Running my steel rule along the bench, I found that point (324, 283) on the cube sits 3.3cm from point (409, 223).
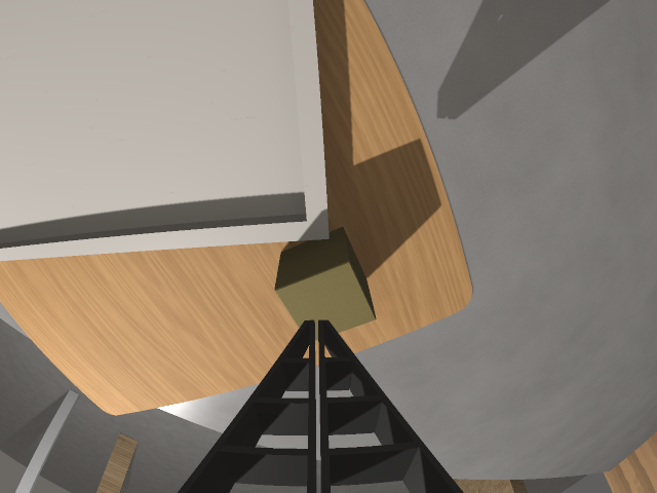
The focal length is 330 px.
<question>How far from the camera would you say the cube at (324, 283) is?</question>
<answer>8.1cm.</answer>
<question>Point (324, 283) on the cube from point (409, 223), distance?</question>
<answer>3.3cm.</answer>
